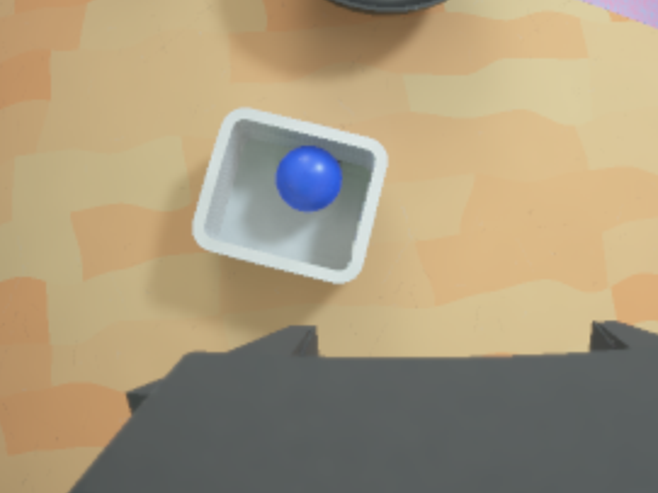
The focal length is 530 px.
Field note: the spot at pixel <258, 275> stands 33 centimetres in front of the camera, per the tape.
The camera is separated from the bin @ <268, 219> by 33 centimetres.
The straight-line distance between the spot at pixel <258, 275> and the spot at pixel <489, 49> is 22 centimetres.
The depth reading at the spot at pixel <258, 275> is 33 centimetres.
